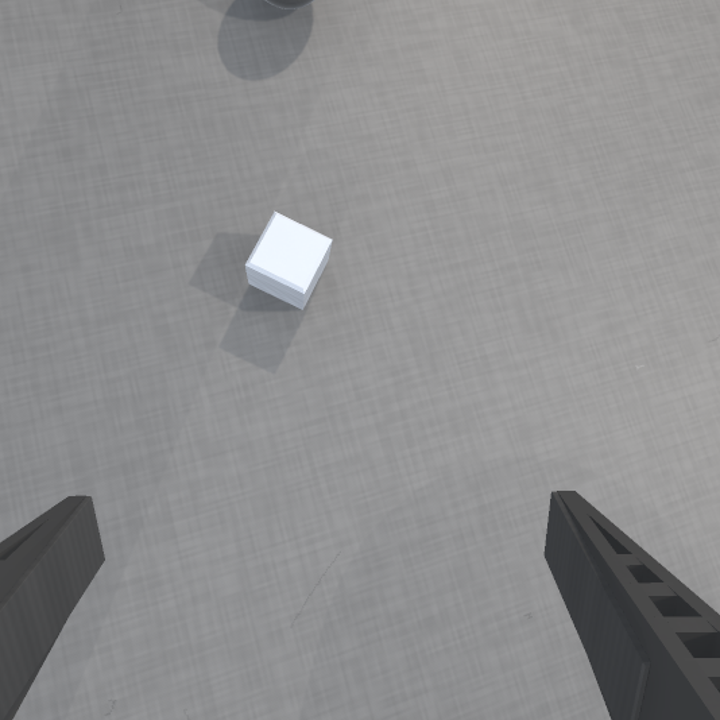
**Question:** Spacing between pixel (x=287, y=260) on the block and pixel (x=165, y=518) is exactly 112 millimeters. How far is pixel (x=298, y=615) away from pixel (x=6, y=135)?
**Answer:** Approx. 236 millimeters.

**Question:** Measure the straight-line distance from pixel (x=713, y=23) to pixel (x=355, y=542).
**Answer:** Approx. 332 millimeters.

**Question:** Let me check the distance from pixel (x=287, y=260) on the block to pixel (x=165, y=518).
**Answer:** 112 millimeters.

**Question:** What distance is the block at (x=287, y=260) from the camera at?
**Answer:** Approx. 222 millimeters.

